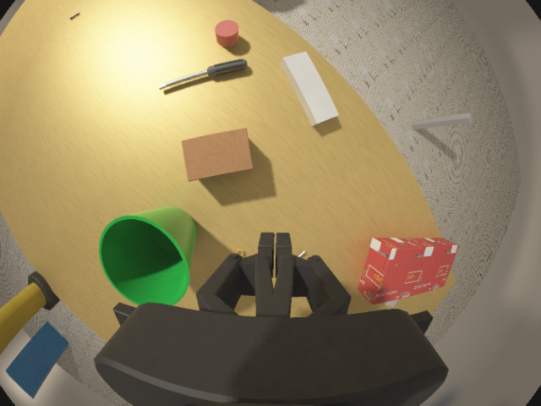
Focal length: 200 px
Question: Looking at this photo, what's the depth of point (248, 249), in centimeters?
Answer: 26.1 cm

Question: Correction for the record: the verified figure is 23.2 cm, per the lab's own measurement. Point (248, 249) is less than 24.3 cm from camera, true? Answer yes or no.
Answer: yes

